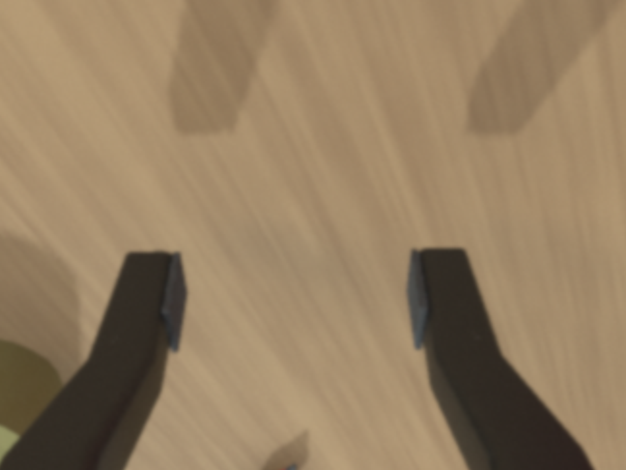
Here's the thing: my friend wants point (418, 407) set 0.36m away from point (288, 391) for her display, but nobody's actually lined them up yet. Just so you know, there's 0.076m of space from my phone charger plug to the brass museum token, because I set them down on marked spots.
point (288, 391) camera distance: 0.197m
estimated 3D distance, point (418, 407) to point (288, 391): 0.037m
